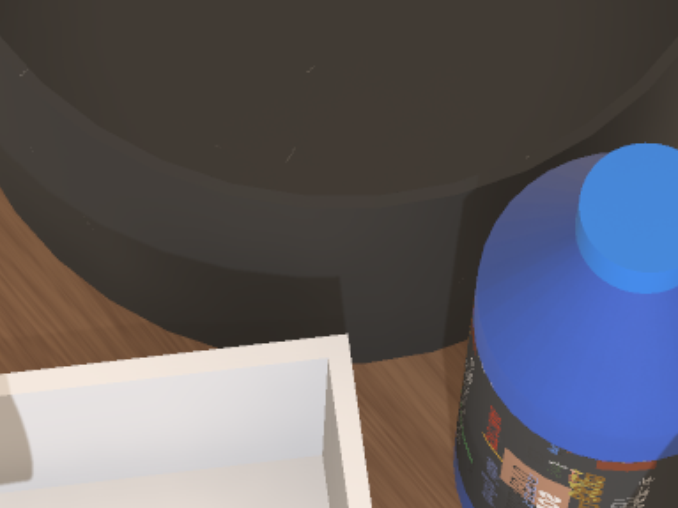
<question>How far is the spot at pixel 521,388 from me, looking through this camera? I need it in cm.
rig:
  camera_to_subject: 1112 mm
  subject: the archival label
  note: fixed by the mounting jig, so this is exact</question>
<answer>109.1 centimetres</answer>
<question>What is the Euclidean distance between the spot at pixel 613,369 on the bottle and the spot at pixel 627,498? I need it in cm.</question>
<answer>6.1 centimetres</answer>
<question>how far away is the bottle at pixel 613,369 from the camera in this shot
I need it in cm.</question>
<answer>107.7 centimetres</answer>
